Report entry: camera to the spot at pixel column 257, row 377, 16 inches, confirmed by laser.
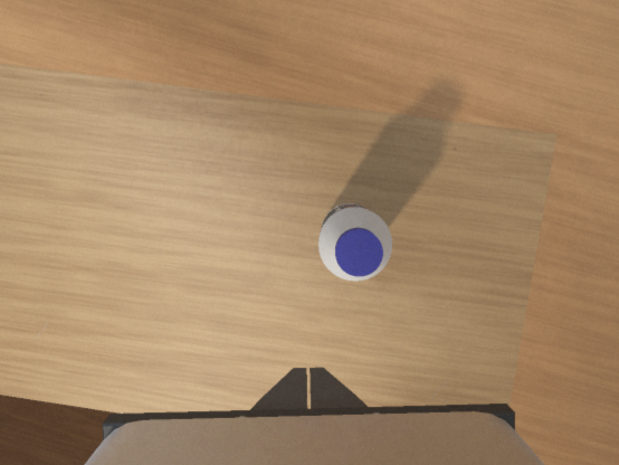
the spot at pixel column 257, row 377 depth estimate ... 16 inches.
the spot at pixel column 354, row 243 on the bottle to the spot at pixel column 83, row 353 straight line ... 11 inches.
